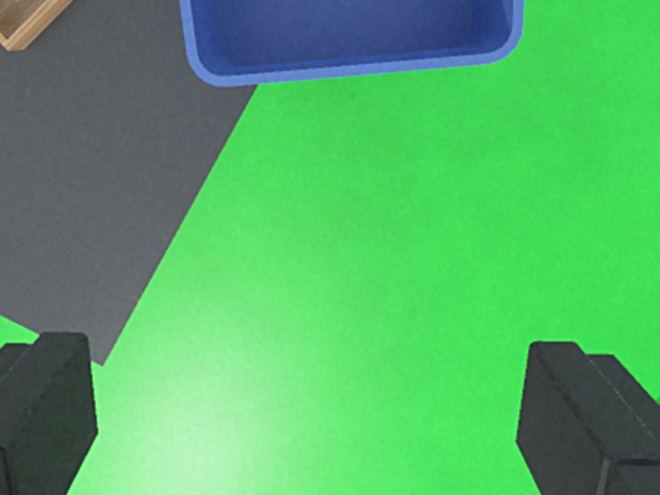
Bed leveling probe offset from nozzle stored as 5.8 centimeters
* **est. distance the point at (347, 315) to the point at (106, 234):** 18 centimeters.
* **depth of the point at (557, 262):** 44 centimeters.
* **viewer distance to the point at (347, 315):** 45 centimeters.
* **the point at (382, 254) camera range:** 43 centimeters.
